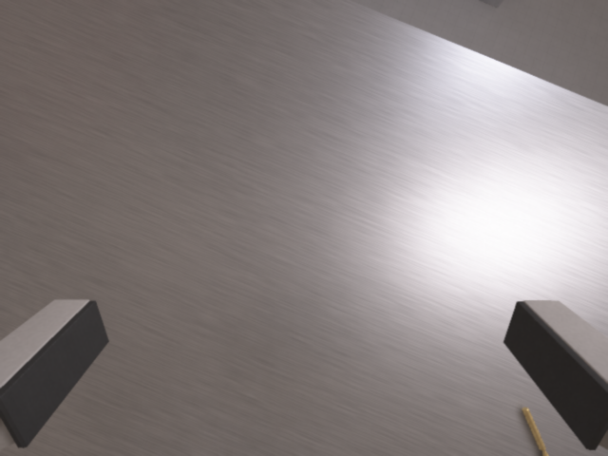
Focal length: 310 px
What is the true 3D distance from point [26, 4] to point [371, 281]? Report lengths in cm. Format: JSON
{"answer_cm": 30.4}
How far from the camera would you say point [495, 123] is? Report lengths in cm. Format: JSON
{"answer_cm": 22.7}
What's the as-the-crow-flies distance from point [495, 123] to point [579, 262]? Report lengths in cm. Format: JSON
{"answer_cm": 11.2}
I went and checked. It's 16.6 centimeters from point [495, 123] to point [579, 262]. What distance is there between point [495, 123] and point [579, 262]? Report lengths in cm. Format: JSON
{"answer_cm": 16.6}
